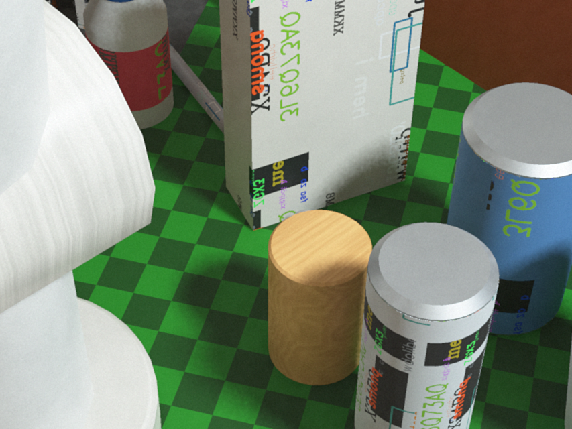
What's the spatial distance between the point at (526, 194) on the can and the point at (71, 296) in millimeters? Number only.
210

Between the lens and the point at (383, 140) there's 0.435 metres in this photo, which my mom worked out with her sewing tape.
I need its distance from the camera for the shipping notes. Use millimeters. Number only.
435

